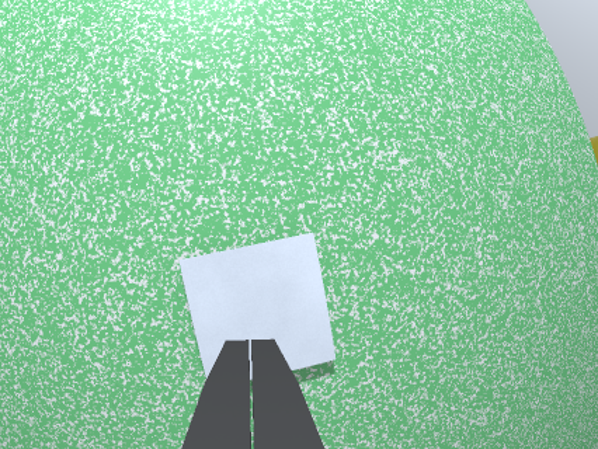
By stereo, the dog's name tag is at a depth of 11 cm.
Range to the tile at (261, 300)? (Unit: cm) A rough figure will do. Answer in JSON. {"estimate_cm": 14}
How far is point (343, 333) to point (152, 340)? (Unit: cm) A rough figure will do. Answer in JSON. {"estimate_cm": 8}
